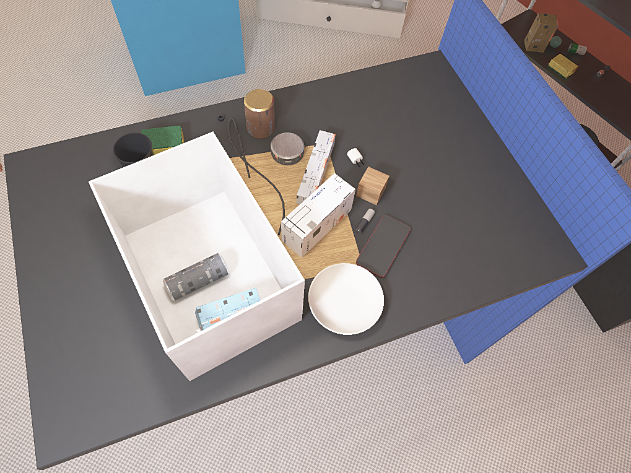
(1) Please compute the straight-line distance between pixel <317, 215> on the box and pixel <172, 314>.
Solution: approx. 37.8 cm
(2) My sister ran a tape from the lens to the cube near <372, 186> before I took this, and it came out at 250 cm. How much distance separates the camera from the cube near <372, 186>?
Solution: 250 cm
